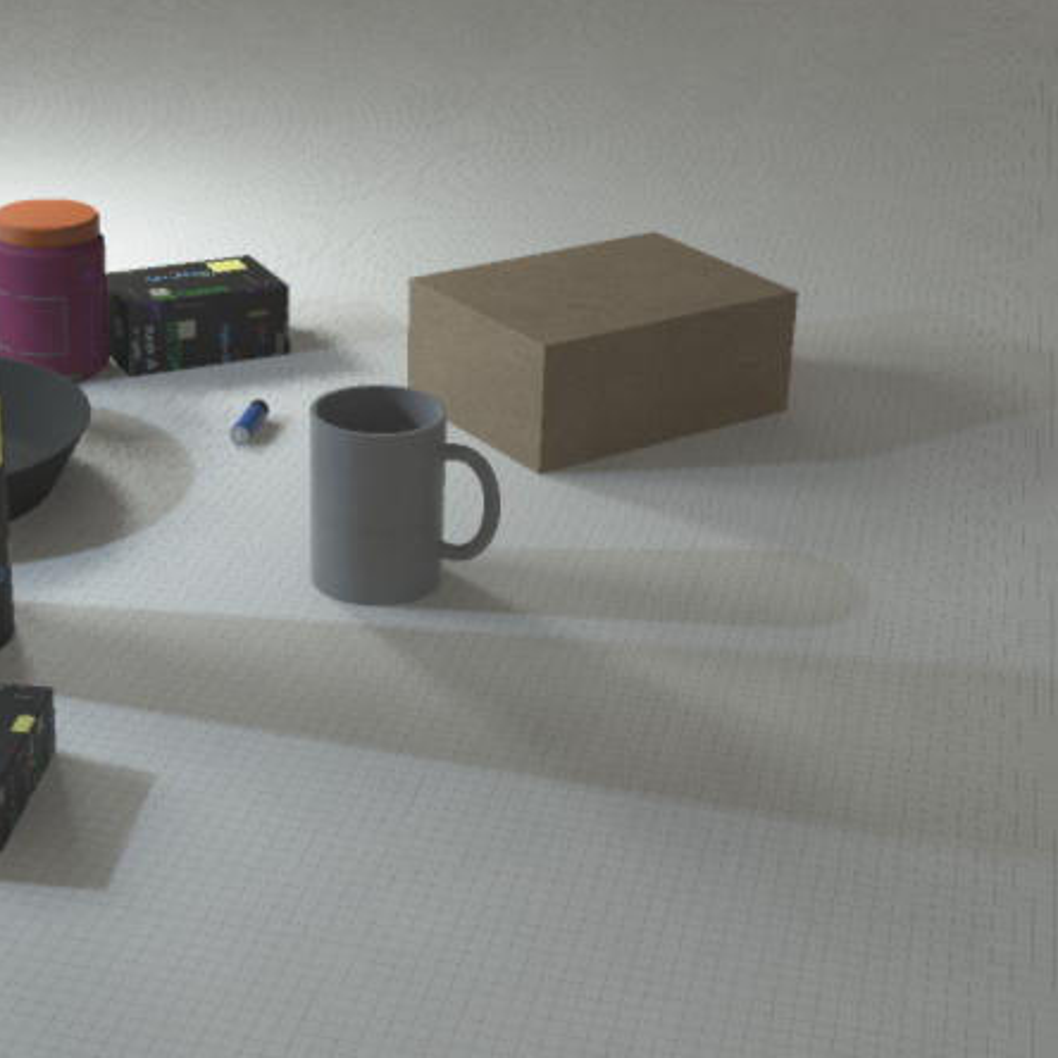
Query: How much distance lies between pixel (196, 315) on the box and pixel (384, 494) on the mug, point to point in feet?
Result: approx. 1.3 ft
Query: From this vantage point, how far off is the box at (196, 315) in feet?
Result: approx. 5.2 ft
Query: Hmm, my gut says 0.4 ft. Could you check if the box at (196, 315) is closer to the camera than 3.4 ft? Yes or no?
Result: no
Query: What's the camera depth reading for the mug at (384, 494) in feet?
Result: approx. 4 ft
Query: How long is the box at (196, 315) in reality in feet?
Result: approx. 0.4 ft
